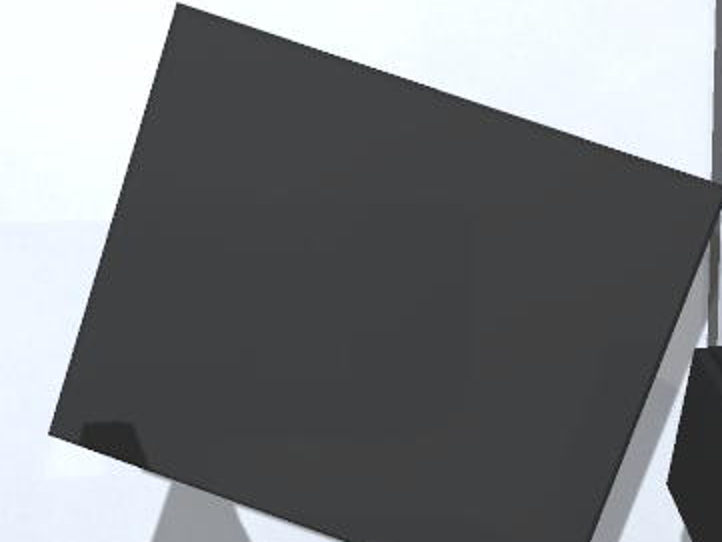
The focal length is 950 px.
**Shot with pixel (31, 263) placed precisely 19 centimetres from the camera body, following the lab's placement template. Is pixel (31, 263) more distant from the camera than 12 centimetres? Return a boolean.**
true

